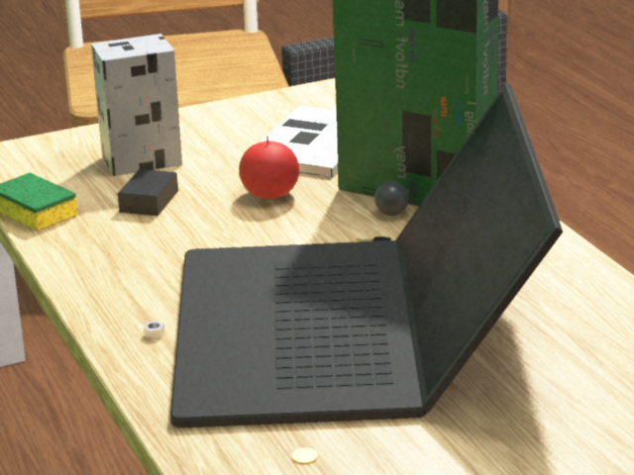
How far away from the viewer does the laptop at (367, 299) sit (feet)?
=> 5.9 ft.
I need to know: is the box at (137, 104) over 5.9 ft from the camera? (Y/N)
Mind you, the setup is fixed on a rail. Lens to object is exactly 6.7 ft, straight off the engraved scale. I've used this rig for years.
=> Y.
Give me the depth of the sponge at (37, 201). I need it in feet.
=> 6.4 ft.
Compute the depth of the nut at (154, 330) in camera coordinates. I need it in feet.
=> 5.6 ft.
